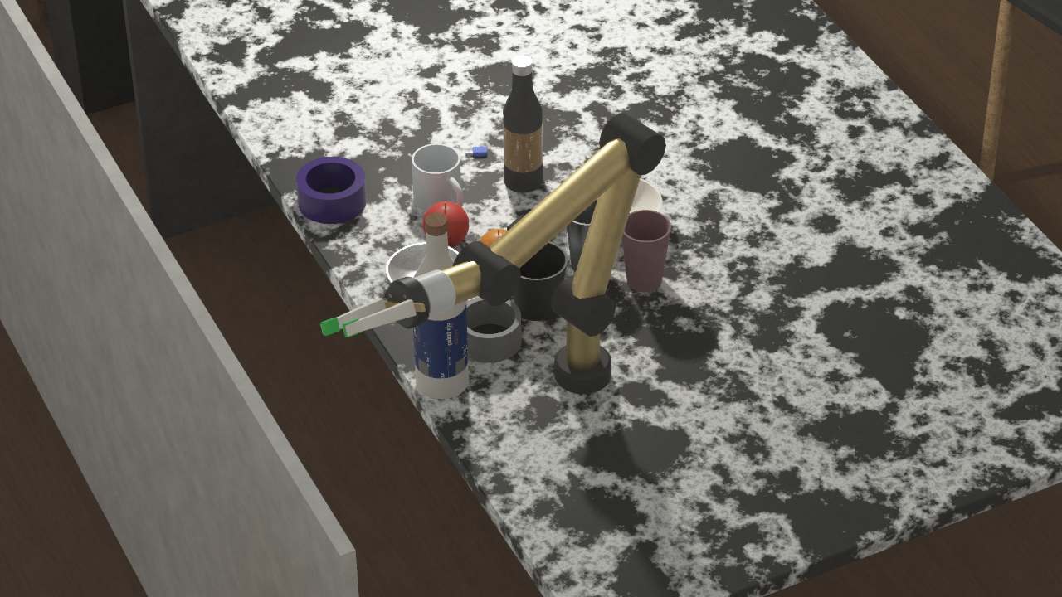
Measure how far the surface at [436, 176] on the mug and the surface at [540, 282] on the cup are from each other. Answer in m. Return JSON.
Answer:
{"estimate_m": 0.31}
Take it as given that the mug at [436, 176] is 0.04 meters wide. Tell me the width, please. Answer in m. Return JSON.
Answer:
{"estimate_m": 0.04}
